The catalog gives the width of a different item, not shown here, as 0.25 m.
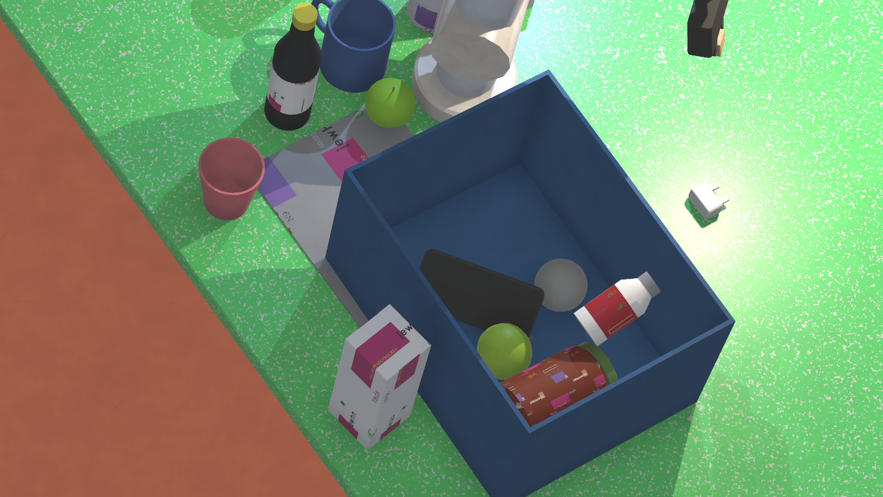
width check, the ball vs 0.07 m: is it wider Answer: No
